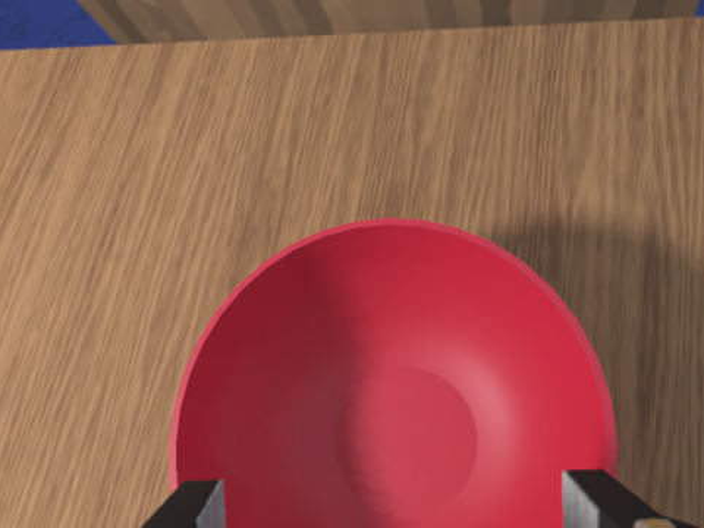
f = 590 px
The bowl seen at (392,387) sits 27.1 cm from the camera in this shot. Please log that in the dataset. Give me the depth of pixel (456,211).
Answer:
Approx. 29.7 cm
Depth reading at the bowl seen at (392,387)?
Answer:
27.1 cm
